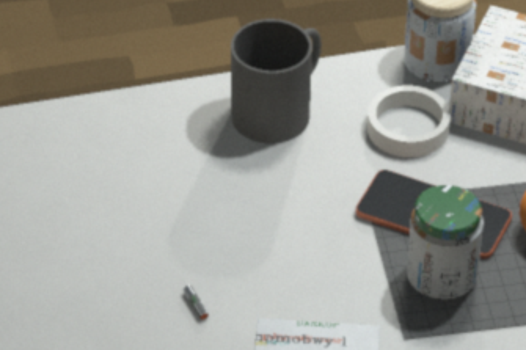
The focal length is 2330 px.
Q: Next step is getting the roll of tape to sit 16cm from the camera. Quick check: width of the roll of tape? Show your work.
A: Depth ≈ 262.8 cm
Endpoints: (368, 121), (449, 121)
Size in the image = 449 − 368 = 81 px
Physical size = depth × size in the image ÷ focal length = 262.8 × 81 ÷ 2330 = 9.1 cm
